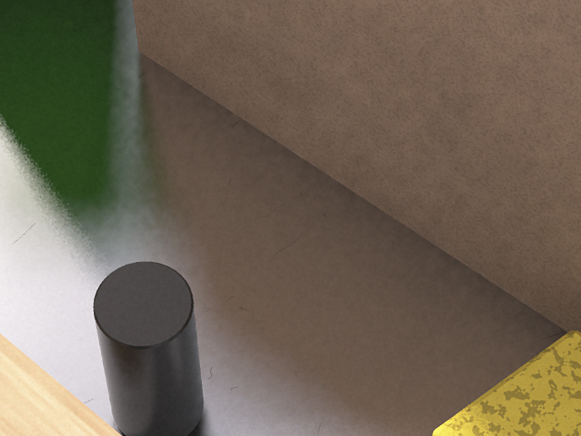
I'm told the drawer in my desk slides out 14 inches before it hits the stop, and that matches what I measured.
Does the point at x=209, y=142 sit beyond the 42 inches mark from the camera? No.
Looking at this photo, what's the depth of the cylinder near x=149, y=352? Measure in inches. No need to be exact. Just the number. 25
